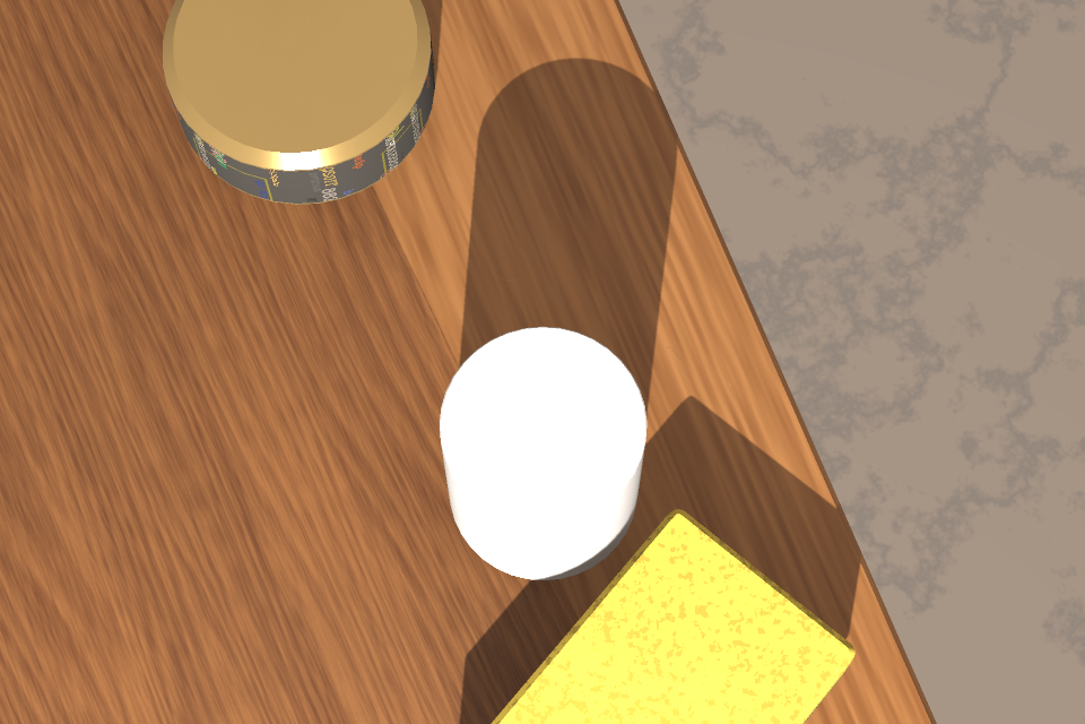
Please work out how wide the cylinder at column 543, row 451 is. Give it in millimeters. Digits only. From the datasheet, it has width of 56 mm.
56
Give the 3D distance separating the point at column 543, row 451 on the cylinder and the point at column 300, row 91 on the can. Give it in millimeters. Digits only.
152
